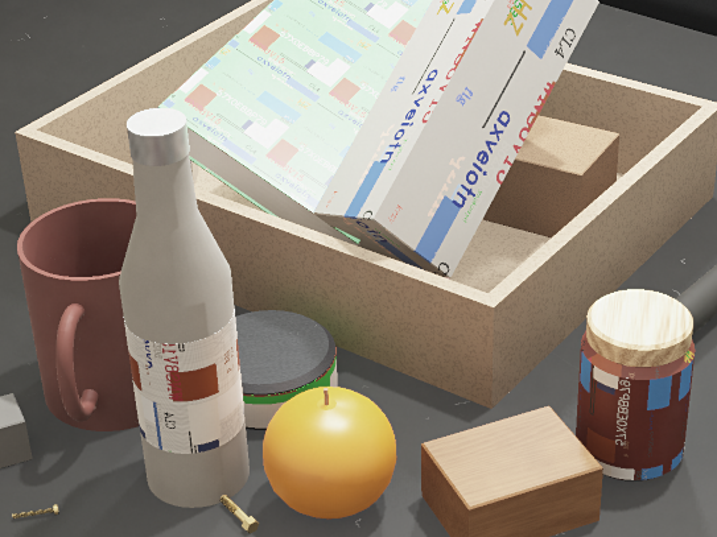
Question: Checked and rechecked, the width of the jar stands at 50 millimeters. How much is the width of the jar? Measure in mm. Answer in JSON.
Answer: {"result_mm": 50}

